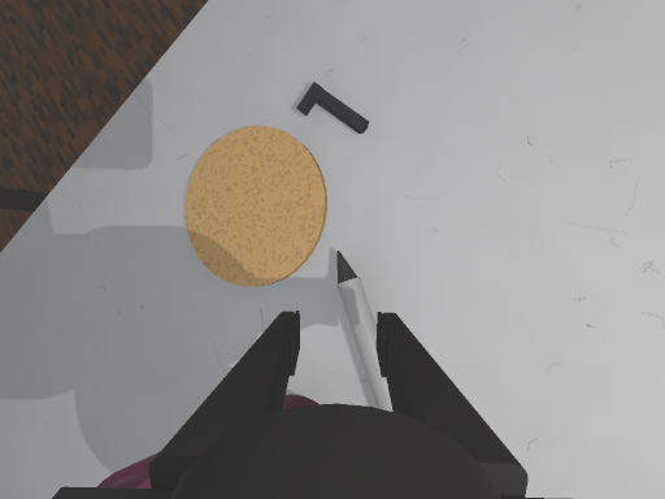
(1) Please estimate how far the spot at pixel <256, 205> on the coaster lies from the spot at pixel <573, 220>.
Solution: 16.5 centimetres
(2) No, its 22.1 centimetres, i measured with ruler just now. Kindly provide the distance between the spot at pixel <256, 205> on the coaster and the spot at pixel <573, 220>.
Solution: 22.1 centimetres
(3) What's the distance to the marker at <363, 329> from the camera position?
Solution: 25 centimetres
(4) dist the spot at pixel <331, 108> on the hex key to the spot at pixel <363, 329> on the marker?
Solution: 16.1 centimetres
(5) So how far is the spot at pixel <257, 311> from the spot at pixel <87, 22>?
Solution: 261.6 centimetres
